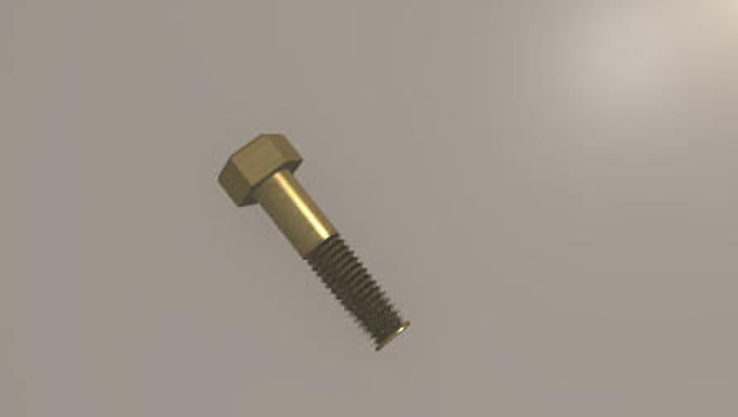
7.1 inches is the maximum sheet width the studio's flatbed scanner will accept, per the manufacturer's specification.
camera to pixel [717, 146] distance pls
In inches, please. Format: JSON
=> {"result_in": 8}
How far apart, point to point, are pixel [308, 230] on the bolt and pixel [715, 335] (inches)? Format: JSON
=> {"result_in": 3.8}
